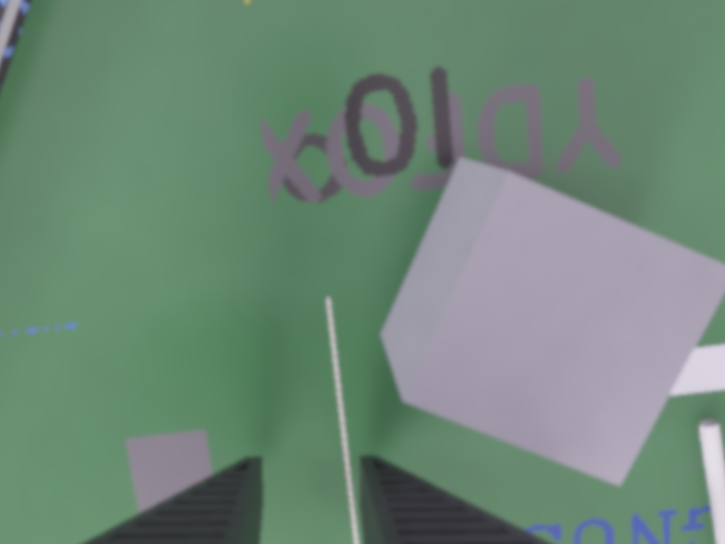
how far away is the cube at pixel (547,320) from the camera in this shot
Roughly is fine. 13 cm.
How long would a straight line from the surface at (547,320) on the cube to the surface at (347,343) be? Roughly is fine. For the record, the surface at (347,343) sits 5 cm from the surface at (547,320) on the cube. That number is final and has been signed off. 5 cm.
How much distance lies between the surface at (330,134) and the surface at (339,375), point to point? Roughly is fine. 5 cm.
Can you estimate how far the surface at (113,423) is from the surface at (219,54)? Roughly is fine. 8 cm.
